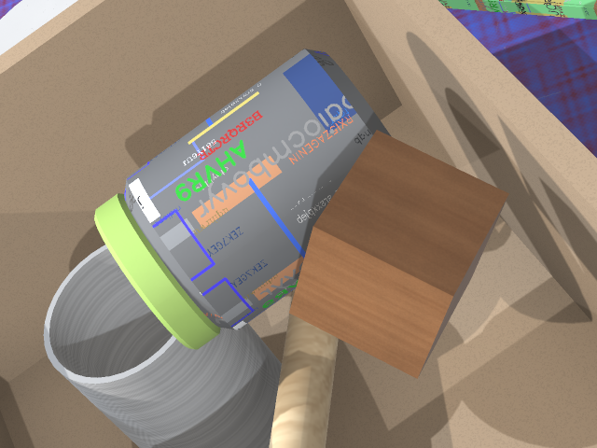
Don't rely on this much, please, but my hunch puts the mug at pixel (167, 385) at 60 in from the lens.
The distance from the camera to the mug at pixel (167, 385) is 24.1 in.
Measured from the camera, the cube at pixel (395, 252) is 18.7 in away.
